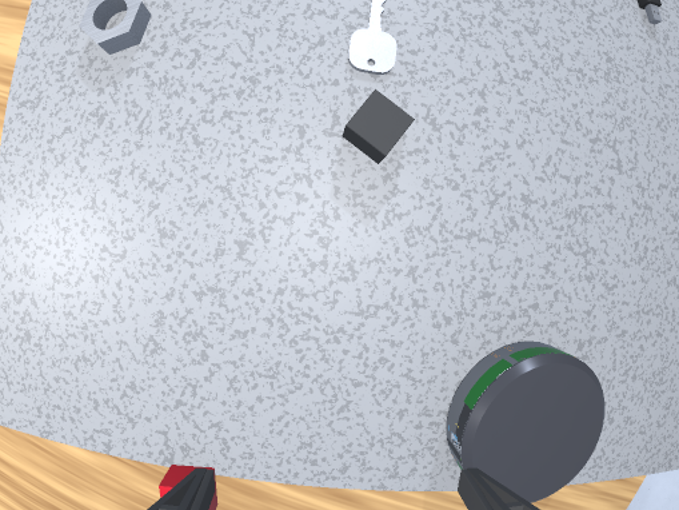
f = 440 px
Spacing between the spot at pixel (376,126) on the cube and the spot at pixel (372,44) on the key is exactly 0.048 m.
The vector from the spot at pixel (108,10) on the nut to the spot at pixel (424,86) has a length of 0.161 m.
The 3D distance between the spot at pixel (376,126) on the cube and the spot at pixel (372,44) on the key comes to 0.048 m.
